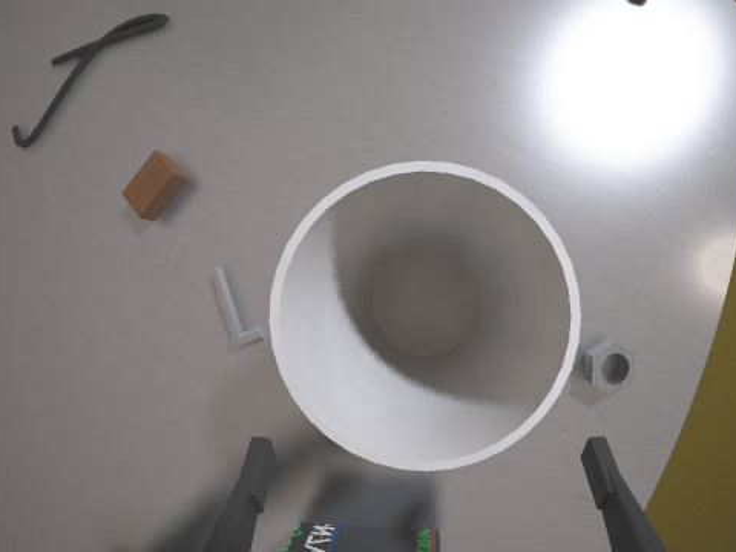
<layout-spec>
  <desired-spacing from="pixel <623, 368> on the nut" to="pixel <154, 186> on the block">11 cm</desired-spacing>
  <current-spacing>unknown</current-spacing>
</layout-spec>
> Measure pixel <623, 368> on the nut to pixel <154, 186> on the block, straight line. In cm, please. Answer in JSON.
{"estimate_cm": 28.2}
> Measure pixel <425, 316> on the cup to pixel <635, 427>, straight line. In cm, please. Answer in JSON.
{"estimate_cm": 14}
